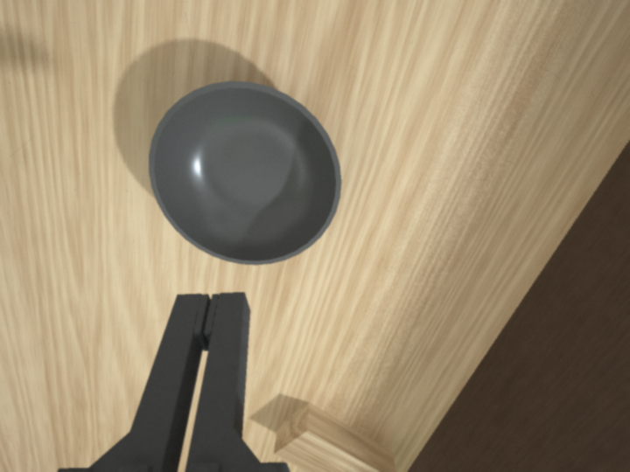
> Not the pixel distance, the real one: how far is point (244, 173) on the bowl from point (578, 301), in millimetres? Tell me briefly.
602 millimetres or so.
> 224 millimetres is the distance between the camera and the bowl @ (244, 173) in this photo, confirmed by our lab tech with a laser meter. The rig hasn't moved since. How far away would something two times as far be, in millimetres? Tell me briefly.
That comes to 448 millimetres.
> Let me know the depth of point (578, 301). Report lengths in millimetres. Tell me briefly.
The camera is 581 millimetres from point (578, 301).
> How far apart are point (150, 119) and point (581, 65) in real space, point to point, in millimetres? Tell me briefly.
240 millimetres
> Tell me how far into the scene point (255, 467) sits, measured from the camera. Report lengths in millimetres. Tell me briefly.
That's 83 millimetres.
